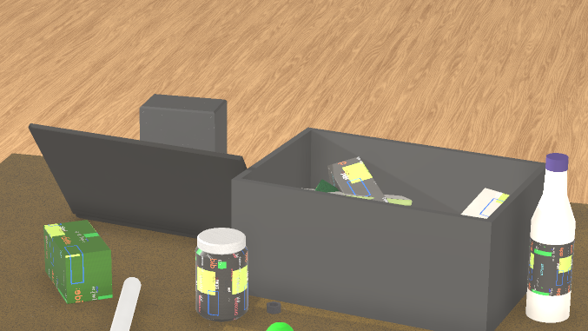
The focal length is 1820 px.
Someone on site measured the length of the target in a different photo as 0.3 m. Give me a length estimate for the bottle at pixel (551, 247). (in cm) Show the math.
Distance: about 247.1 cm
Edges: (547, 321), (557, 153)
Size in the image = sqrt((557 - 547)^2 + (321 - 153)^2) = 168 px
Physical size = distance * size in the image / focal length = 247.1 * 168 / 1820 = 22.8 cm
